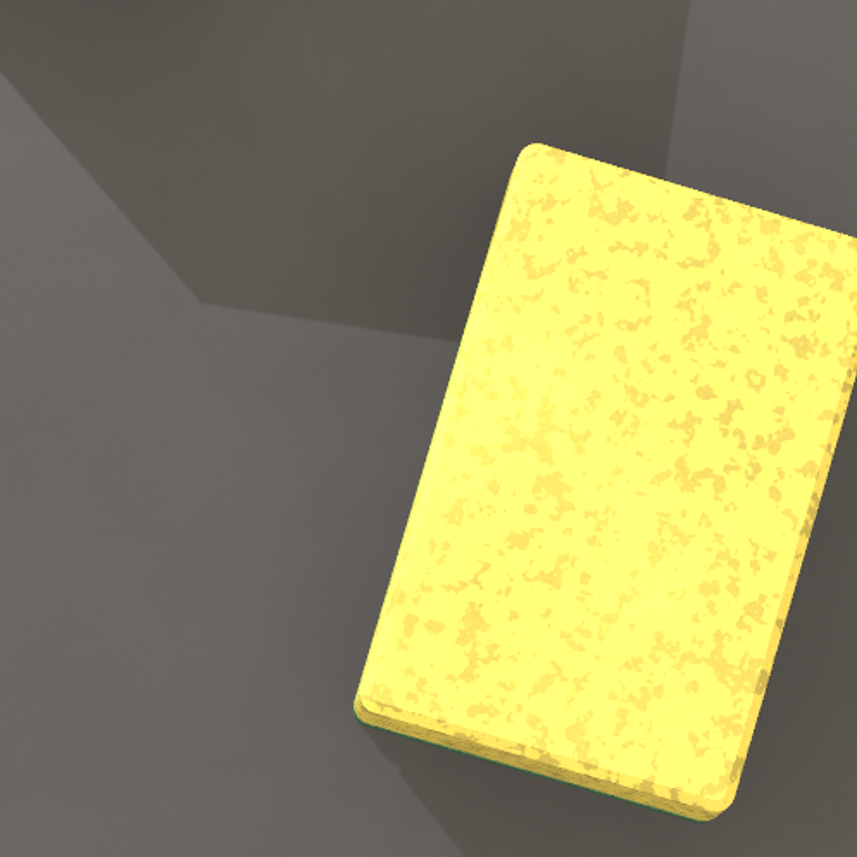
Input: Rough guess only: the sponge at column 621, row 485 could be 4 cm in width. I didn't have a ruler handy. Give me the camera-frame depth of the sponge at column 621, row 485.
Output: That's 158 cm.
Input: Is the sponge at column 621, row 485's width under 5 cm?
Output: no
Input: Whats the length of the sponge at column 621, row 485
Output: About 11 cm, I think.
